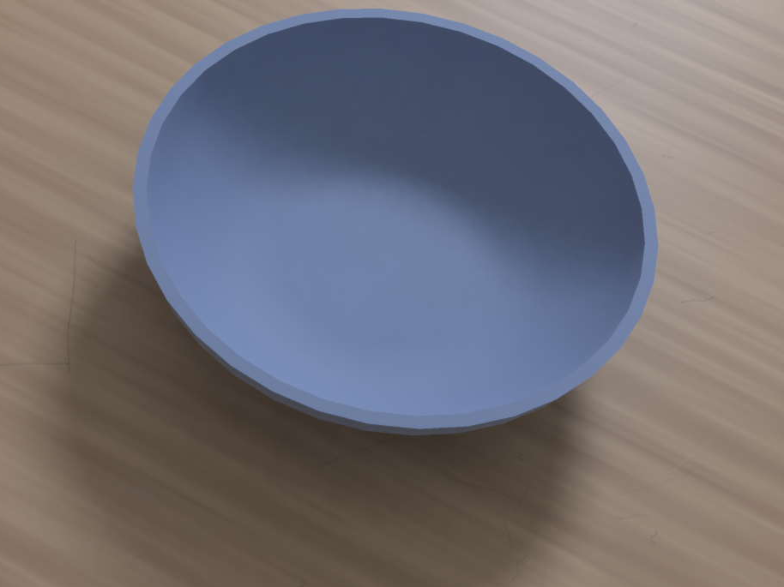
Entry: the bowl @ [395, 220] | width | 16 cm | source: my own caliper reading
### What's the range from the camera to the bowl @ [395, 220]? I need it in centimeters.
48.6 cm

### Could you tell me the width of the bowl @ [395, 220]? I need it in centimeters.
16 cm

